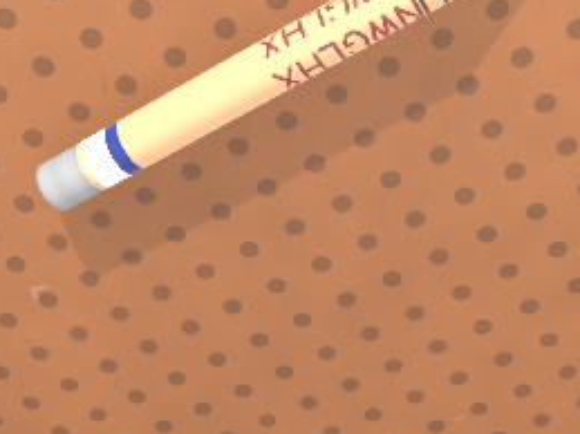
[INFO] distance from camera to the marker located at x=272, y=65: 24.3 cm
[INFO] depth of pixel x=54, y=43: 25.4 cm
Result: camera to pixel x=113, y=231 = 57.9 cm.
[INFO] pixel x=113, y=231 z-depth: 57.9 cm
